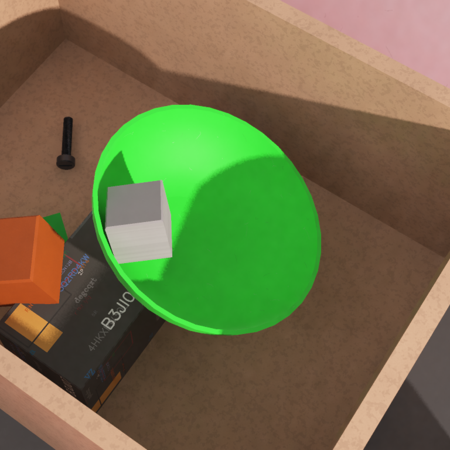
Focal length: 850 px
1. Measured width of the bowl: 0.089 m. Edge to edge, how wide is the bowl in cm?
8.9cm
